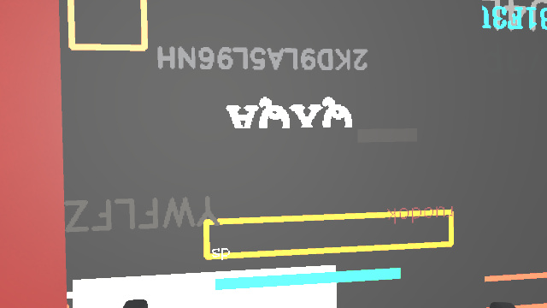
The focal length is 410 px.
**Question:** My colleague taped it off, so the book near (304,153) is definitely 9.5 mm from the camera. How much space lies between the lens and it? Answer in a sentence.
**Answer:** I think there's been a mix-up: it looks like 9.5 centimeters, not 9.5 mm.

